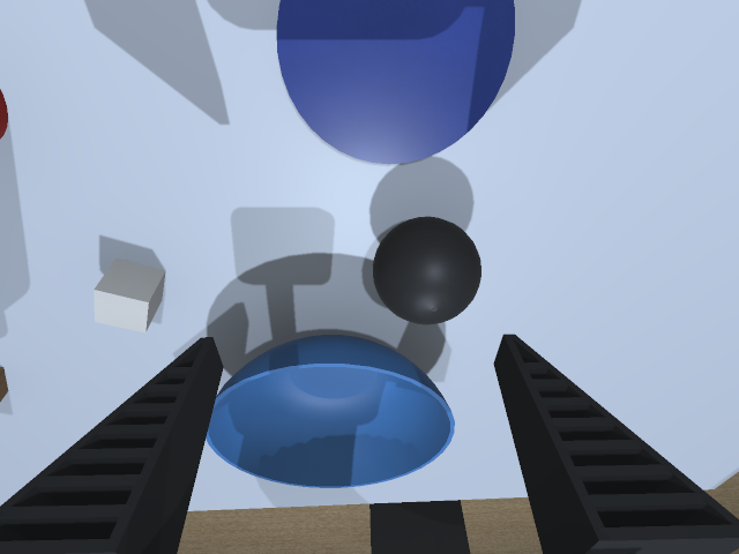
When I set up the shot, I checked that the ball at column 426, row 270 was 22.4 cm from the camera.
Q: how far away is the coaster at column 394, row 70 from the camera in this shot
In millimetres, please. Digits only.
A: 207
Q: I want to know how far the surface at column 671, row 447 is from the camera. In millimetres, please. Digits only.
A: 514
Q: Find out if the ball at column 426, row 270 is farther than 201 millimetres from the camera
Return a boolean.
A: true
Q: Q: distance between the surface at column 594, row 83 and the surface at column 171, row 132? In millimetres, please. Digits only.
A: 235
